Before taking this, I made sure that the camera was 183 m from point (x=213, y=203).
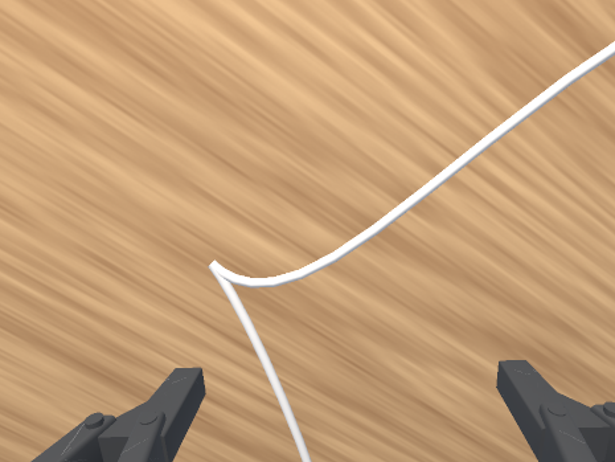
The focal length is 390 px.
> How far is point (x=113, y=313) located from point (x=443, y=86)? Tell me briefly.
approx 187 millimetres
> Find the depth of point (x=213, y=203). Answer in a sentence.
183 m can't be right. It looks like about 183 millimetres.
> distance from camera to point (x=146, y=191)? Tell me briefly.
About 184 millimetres.
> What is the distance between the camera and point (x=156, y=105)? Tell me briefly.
173 millimetres.
